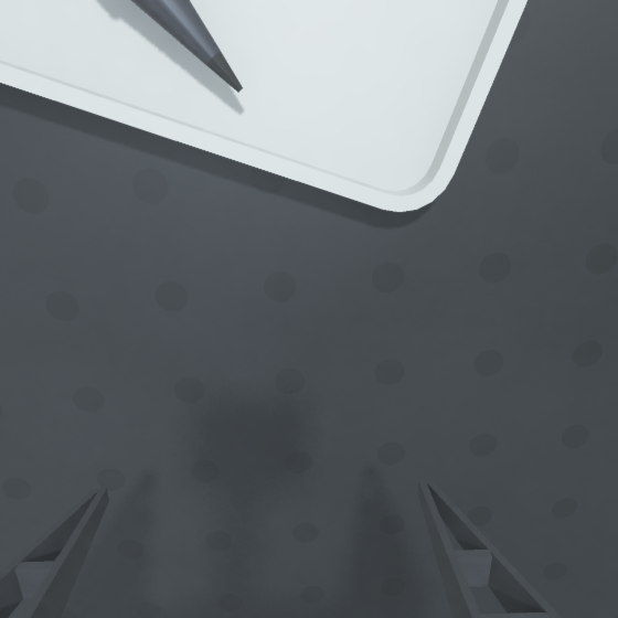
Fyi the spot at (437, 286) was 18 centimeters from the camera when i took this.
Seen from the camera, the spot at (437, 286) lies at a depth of 18 centimeters.
